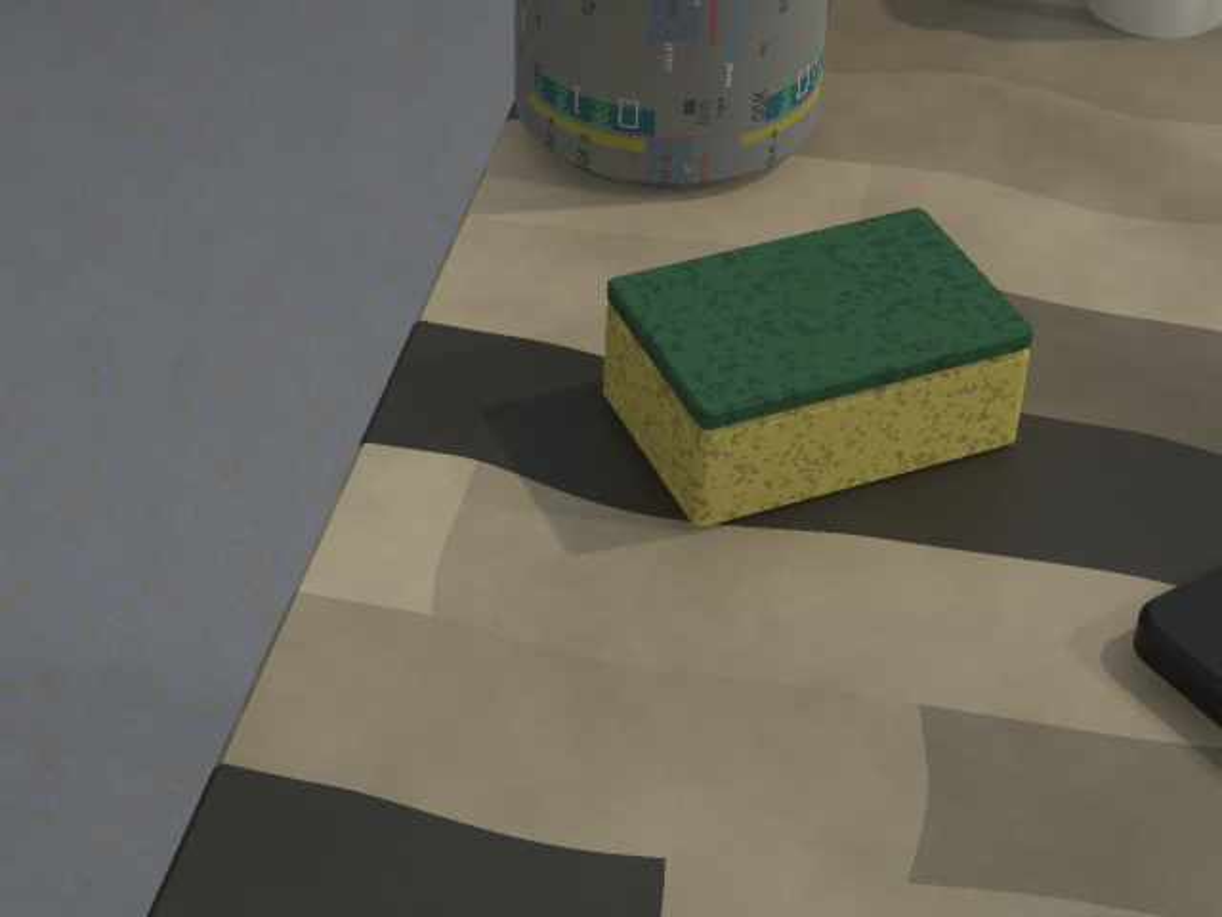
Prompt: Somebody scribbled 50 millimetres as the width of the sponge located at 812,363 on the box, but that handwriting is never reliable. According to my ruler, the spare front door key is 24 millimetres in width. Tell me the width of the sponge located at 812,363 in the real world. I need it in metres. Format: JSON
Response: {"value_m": 0.066}

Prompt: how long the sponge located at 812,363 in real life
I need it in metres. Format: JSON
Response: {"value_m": 0.101}

